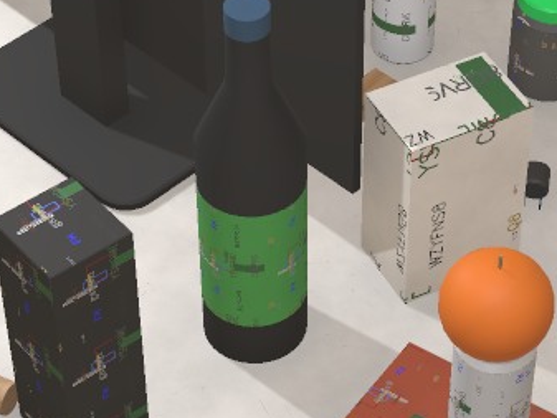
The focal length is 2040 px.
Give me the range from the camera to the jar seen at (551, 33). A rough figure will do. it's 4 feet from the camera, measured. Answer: 4 feet
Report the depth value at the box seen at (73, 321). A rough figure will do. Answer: ~3 feet
